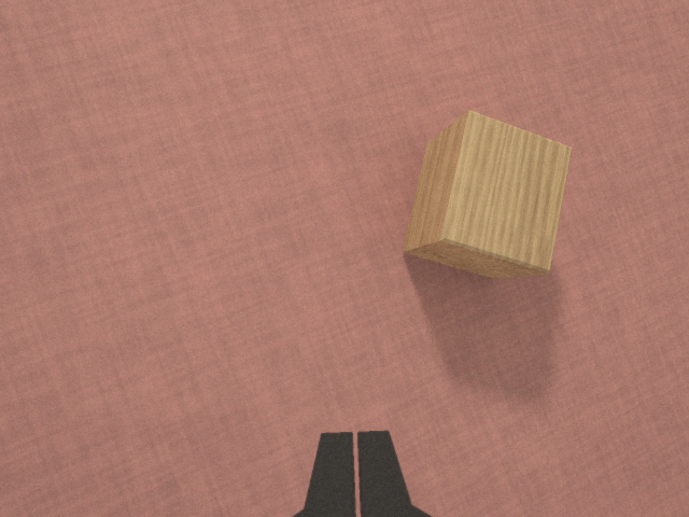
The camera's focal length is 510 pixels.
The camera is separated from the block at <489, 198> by 21.1 cm.
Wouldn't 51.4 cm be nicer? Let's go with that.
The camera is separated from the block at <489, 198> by 21.1 cm.
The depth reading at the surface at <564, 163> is 22.1 cm.
